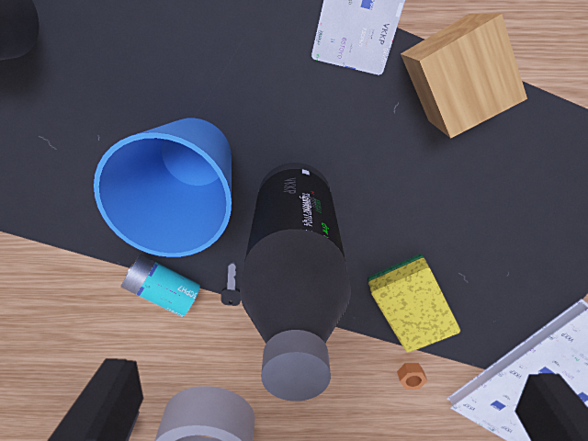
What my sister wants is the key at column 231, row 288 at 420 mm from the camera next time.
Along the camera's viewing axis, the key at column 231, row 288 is 380 mm out.
